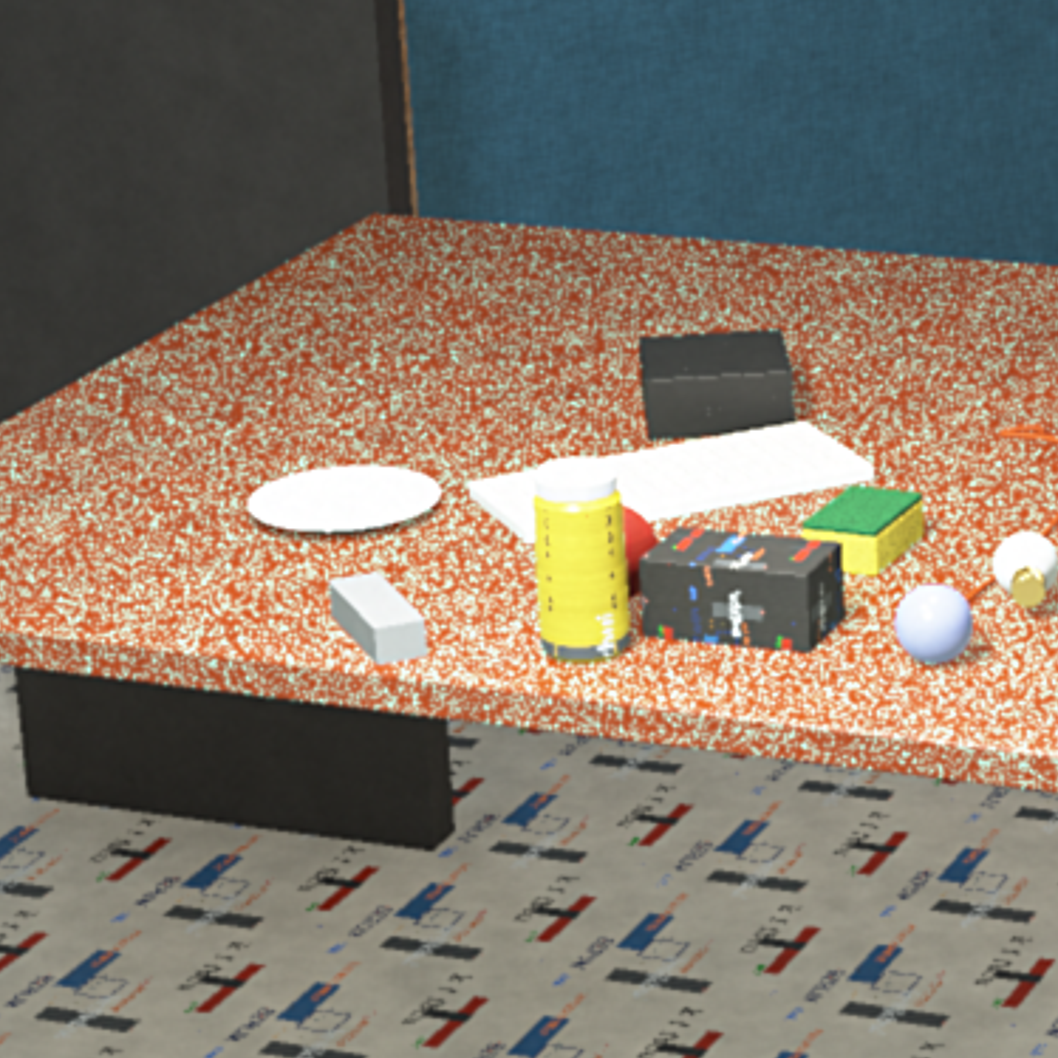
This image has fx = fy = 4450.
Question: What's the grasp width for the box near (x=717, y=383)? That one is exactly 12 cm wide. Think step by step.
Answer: True size = 12.0 cm (your figure)
Answer: 12.0 cm
